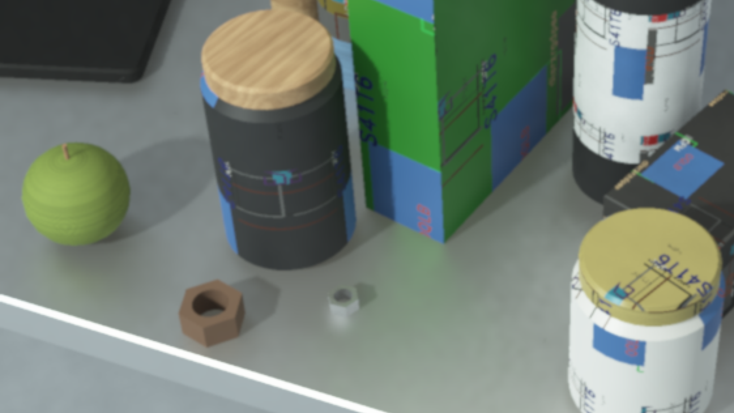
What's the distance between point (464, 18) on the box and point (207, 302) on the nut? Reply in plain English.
Estimated: 22 cm.
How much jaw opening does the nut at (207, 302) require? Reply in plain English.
It measures about 3.7 cm.
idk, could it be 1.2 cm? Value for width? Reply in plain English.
Around 3.7 cm across.
